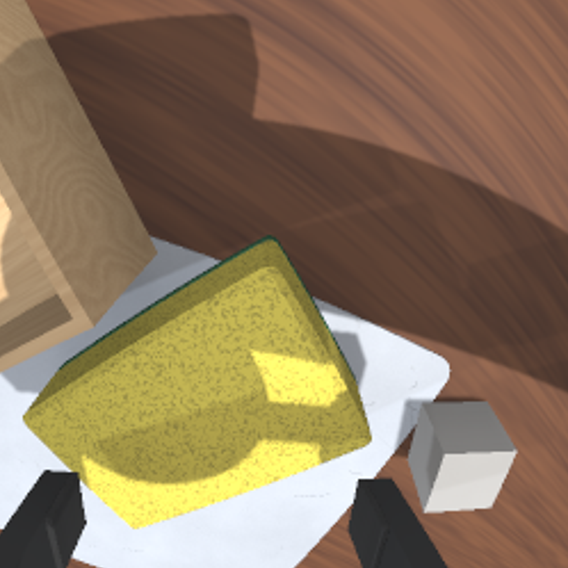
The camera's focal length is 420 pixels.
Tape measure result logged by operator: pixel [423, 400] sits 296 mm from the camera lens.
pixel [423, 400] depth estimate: 296 mm
